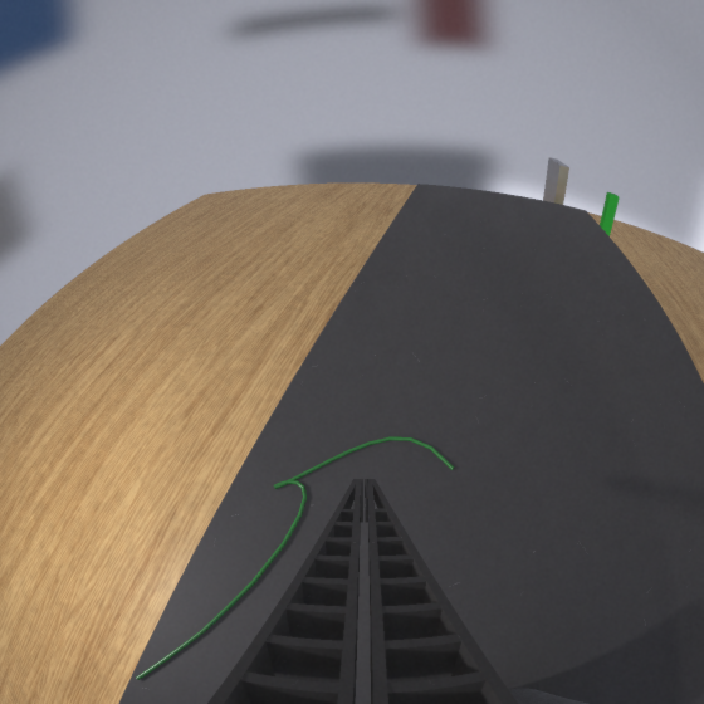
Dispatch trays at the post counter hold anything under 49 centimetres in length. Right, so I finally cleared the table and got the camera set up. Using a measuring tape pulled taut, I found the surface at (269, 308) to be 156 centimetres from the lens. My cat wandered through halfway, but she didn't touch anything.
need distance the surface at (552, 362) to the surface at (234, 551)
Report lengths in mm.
Straight line: 283 mm.
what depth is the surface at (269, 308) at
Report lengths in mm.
According to the information above, 1560 mm.
